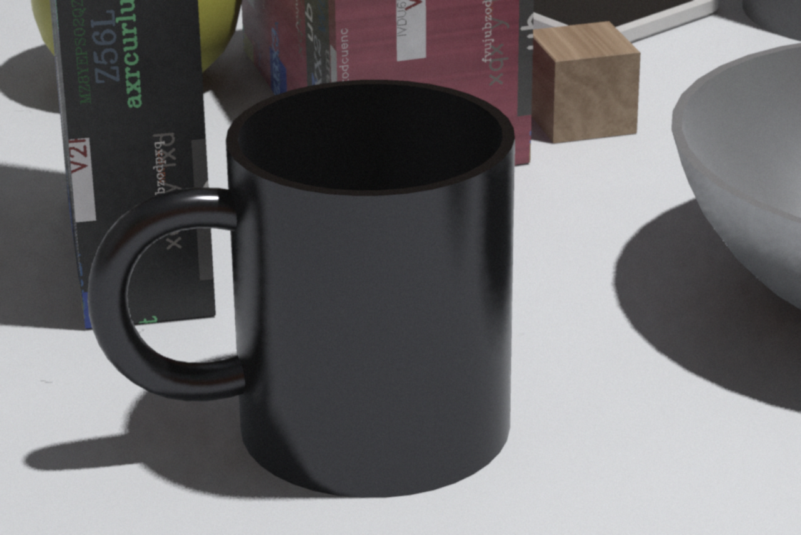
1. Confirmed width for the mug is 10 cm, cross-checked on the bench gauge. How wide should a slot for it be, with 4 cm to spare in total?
That would be 14 cm.
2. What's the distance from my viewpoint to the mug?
That's 47.4 cm.
